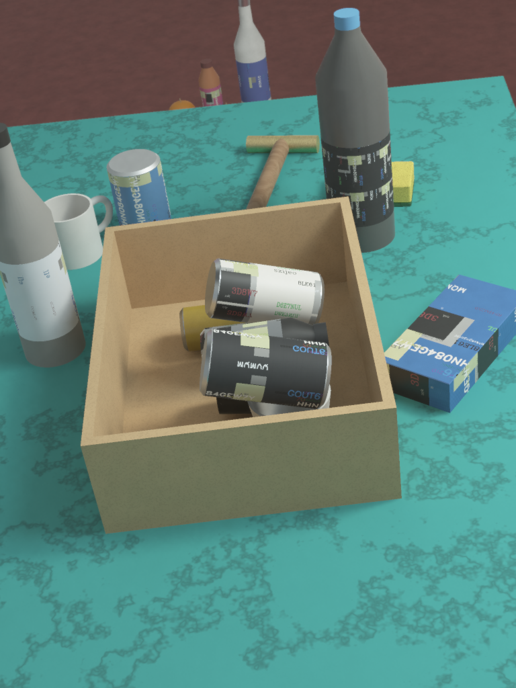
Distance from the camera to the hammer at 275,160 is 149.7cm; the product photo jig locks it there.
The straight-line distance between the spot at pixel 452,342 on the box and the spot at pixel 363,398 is 10.4cm.
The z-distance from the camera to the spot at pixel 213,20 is 425.7cm.
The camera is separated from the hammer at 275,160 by 149.7cm.
